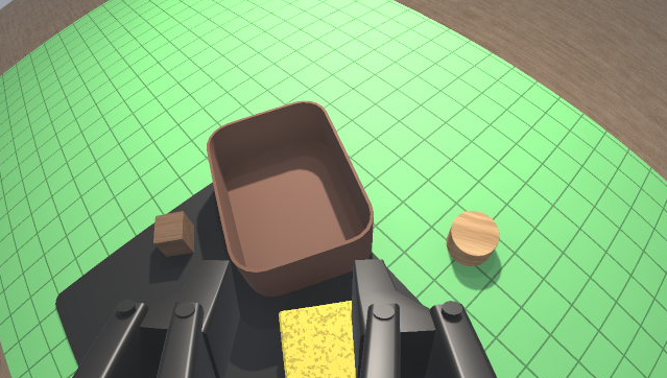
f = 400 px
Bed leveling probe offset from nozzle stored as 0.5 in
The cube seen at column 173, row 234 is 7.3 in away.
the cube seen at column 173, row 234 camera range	7.3 in.
